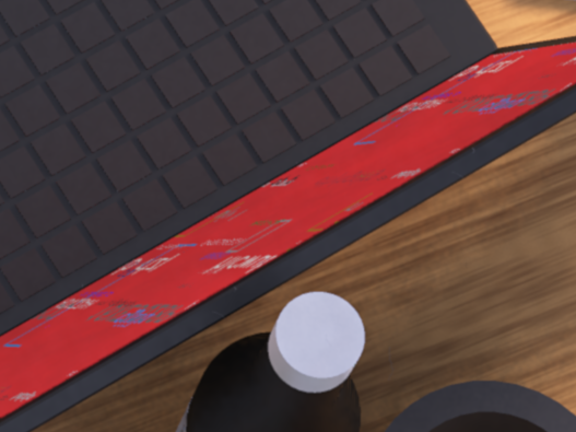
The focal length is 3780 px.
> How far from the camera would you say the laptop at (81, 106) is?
1.51 meters
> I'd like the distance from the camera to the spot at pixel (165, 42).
1.52 meters
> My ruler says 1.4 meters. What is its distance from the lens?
1.4 meters
